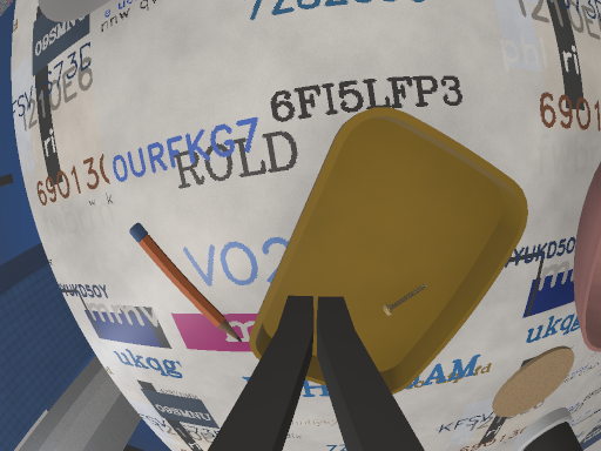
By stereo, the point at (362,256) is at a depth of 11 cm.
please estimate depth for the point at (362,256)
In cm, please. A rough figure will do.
It's 11 cm, as stated.

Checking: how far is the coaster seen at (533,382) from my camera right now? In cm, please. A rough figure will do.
13 cm.

